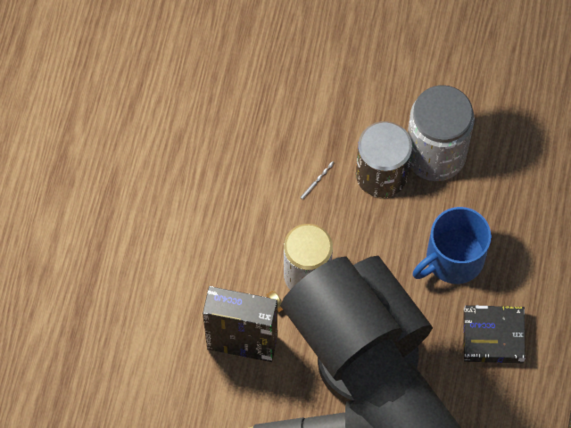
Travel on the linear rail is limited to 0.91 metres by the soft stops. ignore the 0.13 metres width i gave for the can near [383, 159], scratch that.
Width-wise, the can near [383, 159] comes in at 0.07 metres.
